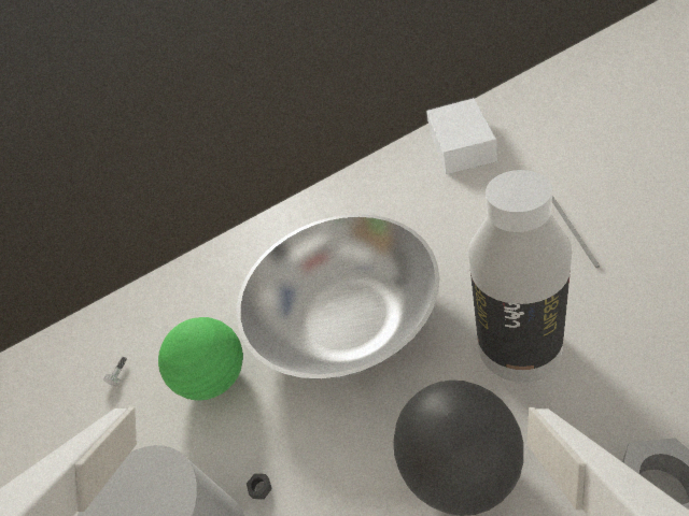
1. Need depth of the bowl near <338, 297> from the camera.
about 40.3 cm
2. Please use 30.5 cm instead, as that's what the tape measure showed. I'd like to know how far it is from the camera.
30.5 cm
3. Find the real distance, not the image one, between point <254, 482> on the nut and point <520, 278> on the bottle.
about 15.1 cm
